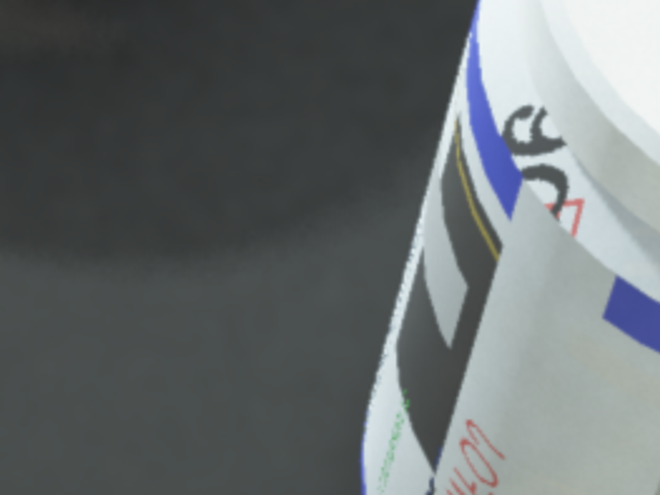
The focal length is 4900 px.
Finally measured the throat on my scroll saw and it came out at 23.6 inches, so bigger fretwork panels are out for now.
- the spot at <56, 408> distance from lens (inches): 26.8
